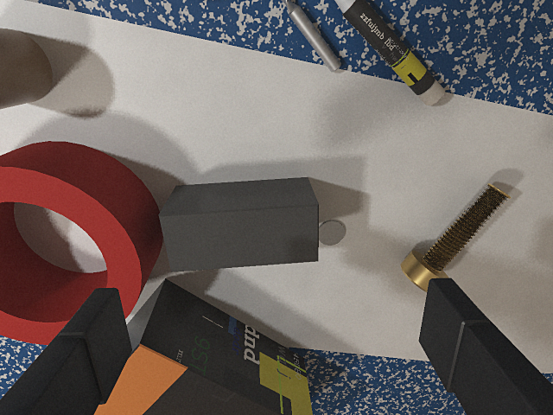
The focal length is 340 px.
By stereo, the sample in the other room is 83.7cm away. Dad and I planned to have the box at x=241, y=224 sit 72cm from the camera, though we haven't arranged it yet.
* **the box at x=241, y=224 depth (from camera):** 17.9cm.
